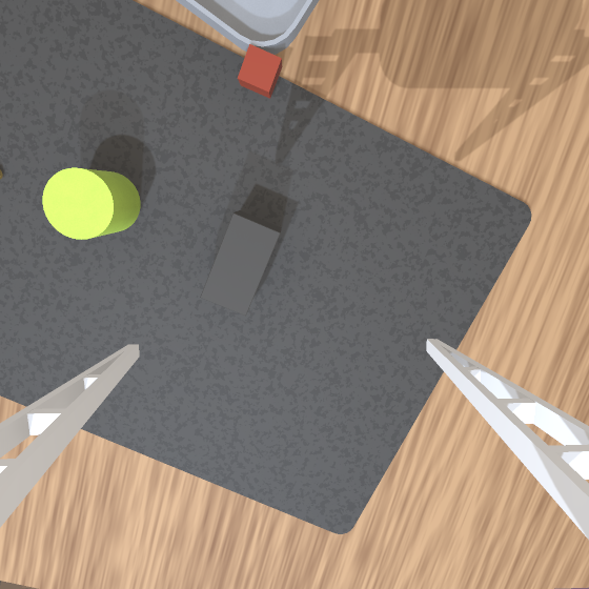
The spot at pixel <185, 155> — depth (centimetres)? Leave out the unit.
29.9
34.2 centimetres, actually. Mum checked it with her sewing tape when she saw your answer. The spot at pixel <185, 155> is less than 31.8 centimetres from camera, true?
No.
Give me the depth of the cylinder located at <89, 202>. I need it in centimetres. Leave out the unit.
29.5
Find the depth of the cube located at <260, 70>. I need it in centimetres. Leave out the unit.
30.9
